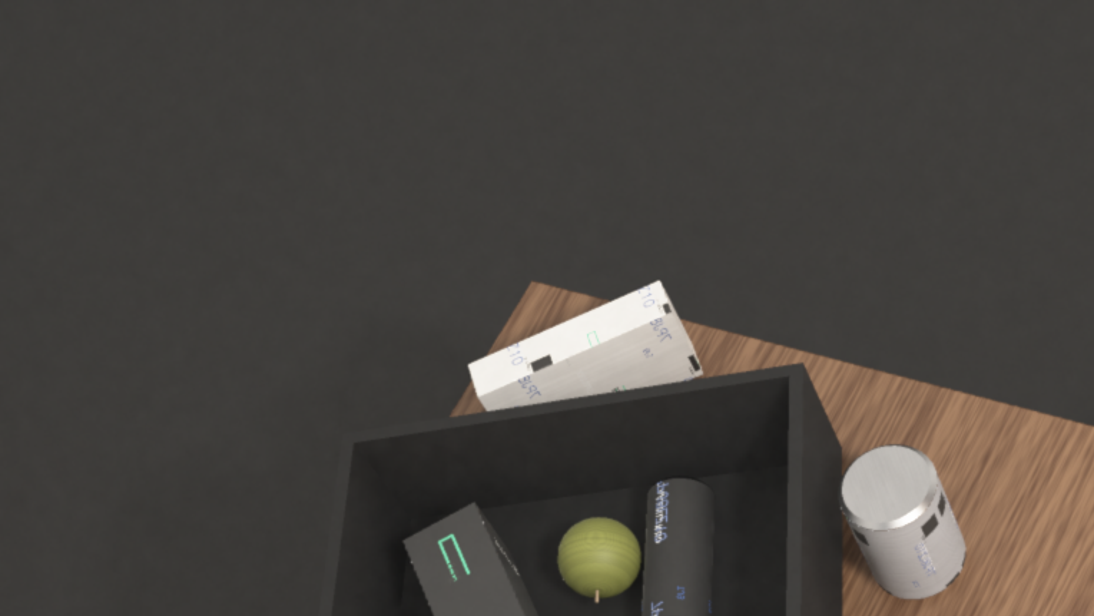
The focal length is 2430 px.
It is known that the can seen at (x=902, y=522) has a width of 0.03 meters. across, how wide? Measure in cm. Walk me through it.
Actual size ≈ 3.0 cm (your figure)
So the width is 3.0 cm.
